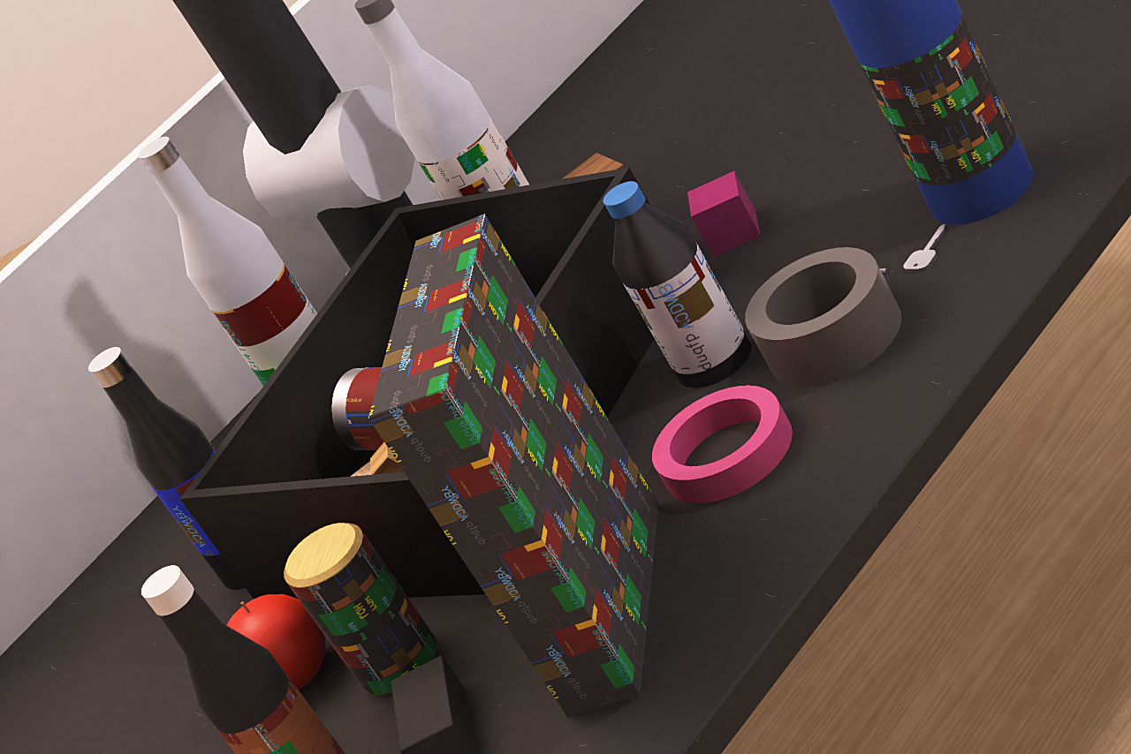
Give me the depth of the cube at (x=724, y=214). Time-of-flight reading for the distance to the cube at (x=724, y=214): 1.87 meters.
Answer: 1.87 meters.
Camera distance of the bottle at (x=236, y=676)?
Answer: 1.47 meters.
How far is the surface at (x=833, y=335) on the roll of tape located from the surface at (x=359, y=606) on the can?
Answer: 0.38 meters.
